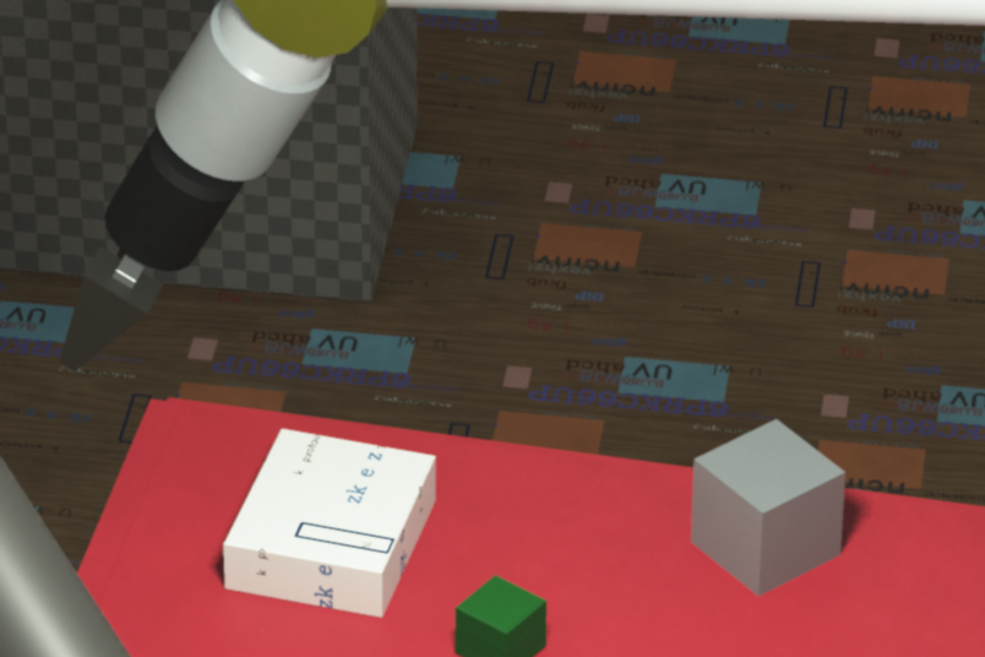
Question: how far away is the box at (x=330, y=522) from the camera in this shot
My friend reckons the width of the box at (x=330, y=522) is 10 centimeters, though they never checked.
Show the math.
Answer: Actual size: about 7.8 cm
Edge pixels: (243, 506), (416, 538)
Size in the image = sqrt((416 - 243)^2 + (538 - 506)^2) = 176 px
Focal length: about 5290 px
Depth = focal length * actual size / size in the image = 5290 * 7.8 / 176 = 234.4 cm
